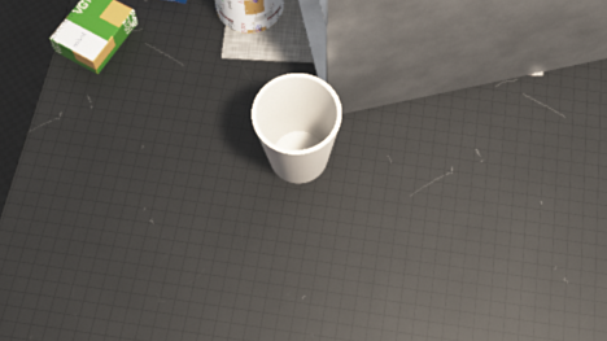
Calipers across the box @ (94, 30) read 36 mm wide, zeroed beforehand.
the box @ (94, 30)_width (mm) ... 36
